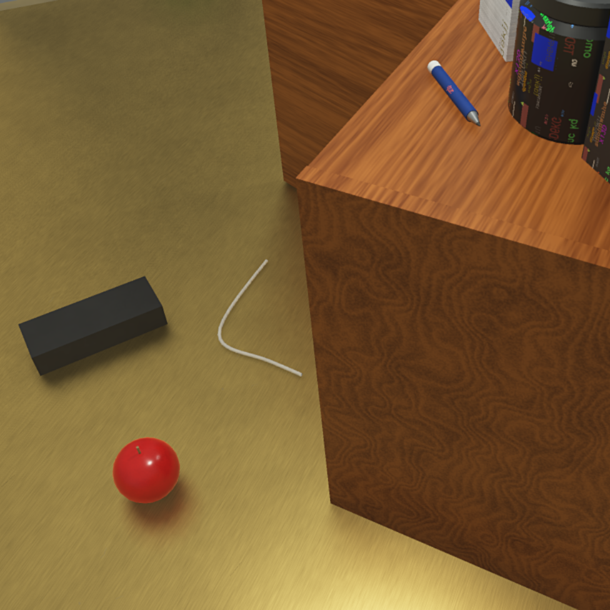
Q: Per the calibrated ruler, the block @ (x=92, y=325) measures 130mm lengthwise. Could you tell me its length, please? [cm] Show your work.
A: Physical size = 13.0 cm (as stated)
So the length is 13.0 cm.
